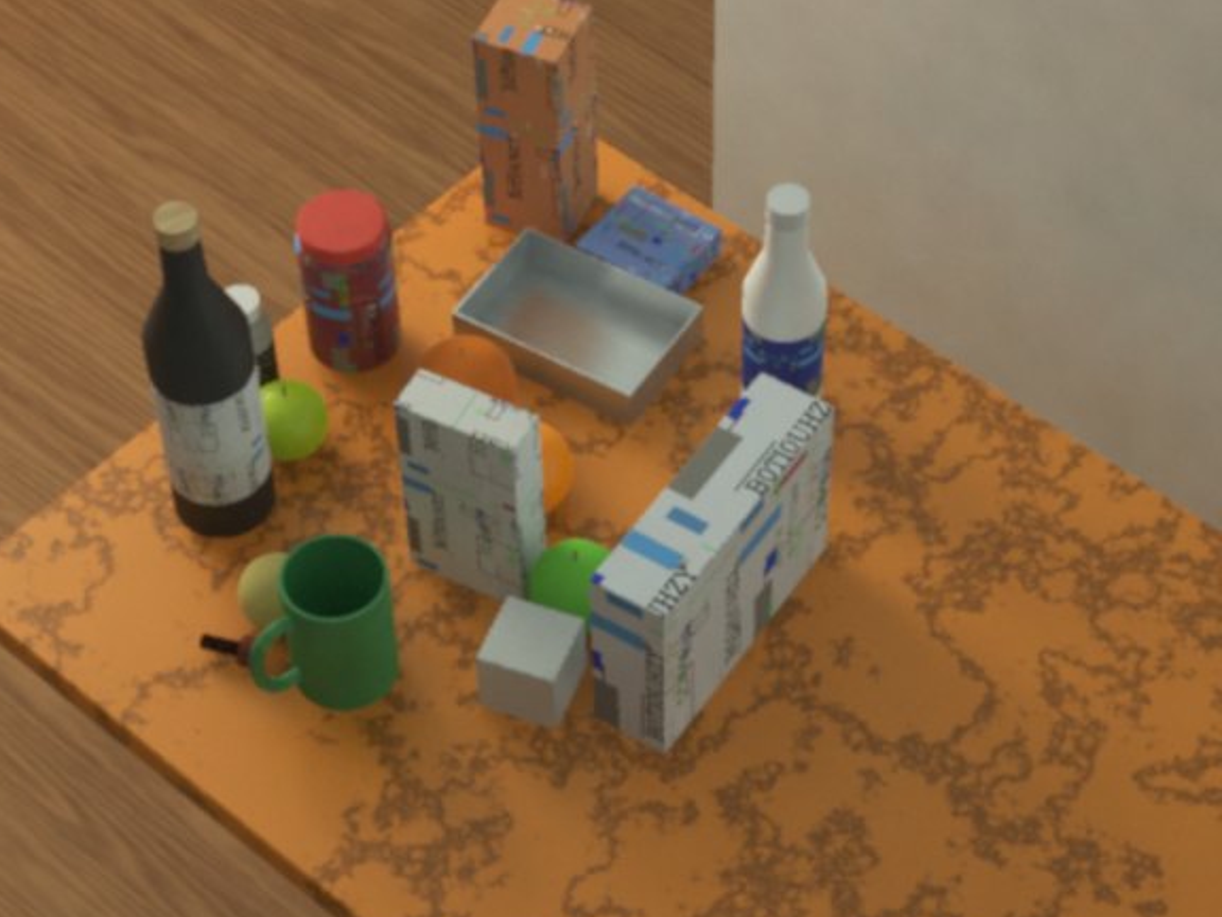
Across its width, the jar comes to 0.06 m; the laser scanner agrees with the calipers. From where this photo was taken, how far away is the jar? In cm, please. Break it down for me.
Physical size = 6.0 cm (from the question)
Endpoints: (302, 287), (395, 275)
Size in pixels = sqrt((395 - 302)^2 + (287 - 275)^2) = 94 px
Focal length ≈ 3210 px
Depth = focal length * physical size / size in pixels = 3210 * 6.0 / 94 = 204.9 cm
